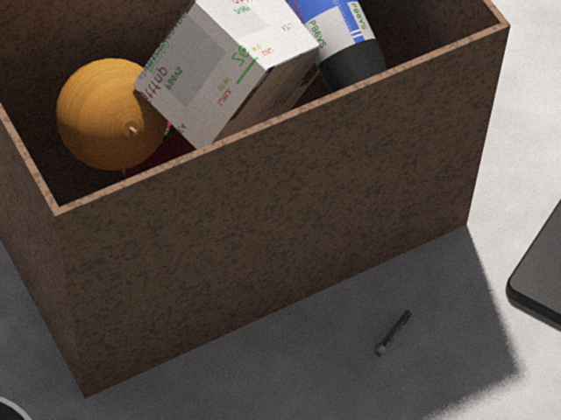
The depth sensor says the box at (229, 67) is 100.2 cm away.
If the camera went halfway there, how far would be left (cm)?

50.1 cm

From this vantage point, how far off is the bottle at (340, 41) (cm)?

104.4 cm

